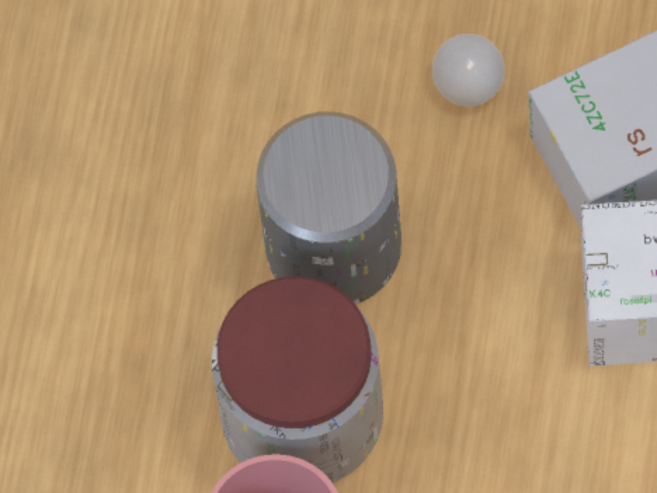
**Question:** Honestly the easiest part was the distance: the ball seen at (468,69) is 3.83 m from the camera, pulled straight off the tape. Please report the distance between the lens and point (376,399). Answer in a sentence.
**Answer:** The z-distance from the camera to point (376,399) is 3.73 m.

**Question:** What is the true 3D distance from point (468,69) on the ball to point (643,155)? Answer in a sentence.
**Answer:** The vector from point (468,69) on the ball to point (643,155) has a length of 0.13 m.

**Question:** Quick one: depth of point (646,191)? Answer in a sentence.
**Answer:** Measured from the camera, point (646,191) is 3.79 m away.

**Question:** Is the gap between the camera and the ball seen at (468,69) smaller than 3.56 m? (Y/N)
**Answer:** N.

